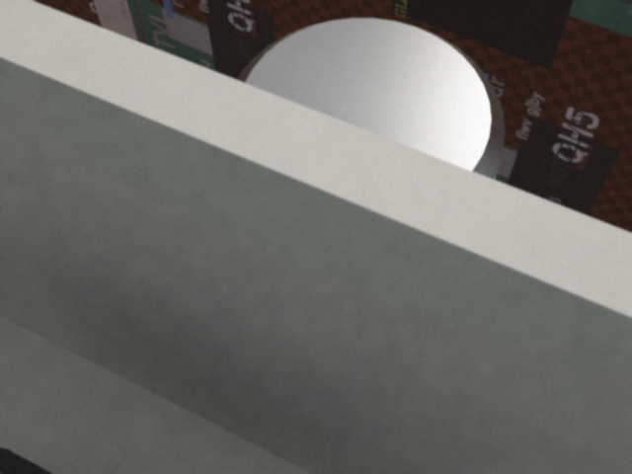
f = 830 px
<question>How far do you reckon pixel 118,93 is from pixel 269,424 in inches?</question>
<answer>5.4 inches</answer>
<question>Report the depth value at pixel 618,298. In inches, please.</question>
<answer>4.4 inches</answer>
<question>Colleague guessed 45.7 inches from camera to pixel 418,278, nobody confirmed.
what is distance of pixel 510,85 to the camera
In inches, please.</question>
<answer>25.3 inches</answer>
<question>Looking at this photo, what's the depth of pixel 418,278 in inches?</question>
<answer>5.1 inches</answer>
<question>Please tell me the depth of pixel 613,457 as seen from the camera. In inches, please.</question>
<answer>5.9 inches</answer>
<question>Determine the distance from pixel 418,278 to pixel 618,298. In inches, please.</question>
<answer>1.2 inches</answer>
